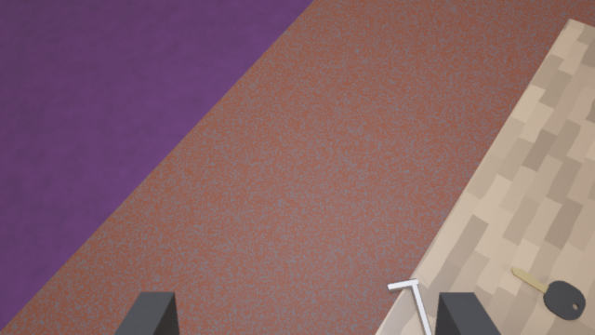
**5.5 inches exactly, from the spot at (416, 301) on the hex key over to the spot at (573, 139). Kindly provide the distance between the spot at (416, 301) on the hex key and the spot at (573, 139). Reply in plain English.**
Measured in 3D, the distance from the spot at (416, 301) on the hex key to the spot at (573, 139) is 5.5 inches.

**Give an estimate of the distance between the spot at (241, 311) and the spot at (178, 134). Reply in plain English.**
The straight-line distance between the spot at (241, 311) and the spot at (178, 134) is 32.8 inches.

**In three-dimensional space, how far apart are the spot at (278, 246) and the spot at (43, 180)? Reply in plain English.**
The vector from the spot at (278, 246) to the spot at (43, 180) has a length of 37.5 inches.

